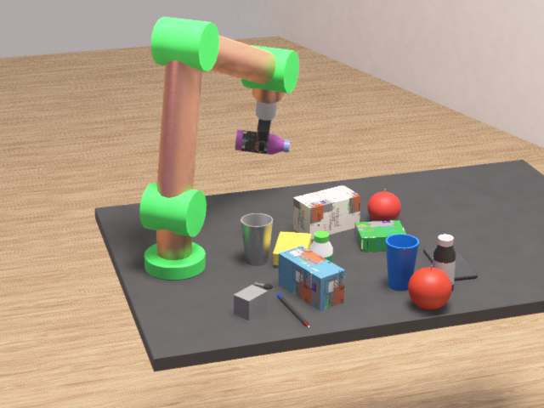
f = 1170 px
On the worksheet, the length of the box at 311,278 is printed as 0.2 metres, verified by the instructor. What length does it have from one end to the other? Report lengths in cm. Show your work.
Real span ≈ 20.0 cm (given)
So the length is 20.0 cm.
